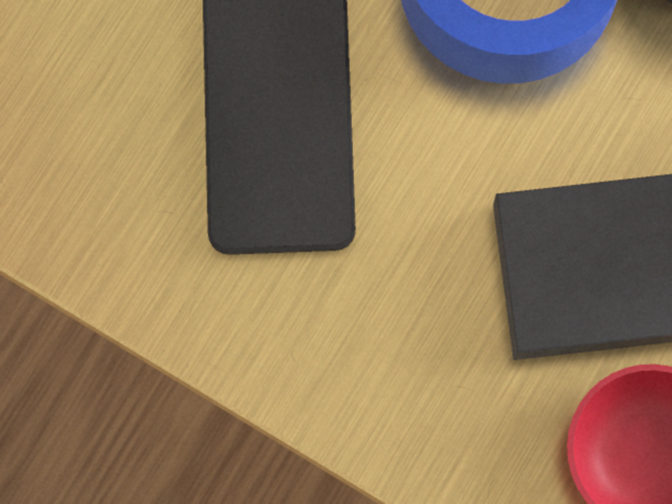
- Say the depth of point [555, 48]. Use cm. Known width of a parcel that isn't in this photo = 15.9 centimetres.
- 92.4 centimetres
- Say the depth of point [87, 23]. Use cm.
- 97.9 centimetres
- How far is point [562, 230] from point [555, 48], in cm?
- 8.6 centimetres
